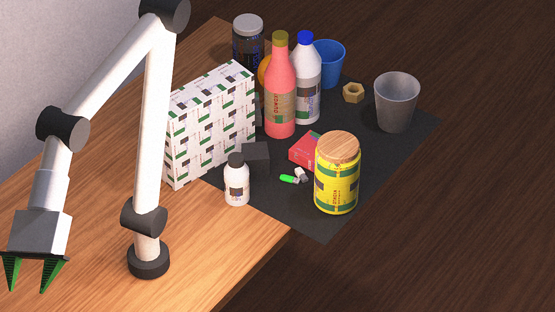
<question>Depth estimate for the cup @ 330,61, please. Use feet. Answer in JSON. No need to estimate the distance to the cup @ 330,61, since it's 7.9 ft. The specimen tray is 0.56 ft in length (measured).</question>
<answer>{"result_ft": 7.9}</answer>
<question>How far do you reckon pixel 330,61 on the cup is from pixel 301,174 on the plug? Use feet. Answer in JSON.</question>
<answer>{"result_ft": 1}</answer>
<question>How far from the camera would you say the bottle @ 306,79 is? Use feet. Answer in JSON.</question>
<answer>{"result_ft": 7.3}</answer>
